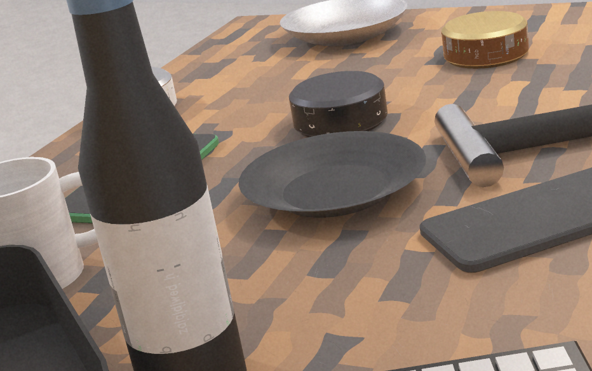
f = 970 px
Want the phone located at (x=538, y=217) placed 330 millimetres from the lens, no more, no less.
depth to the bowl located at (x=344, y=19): 1152 millimetres.
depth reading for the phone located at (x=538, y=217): 630 millimetres.
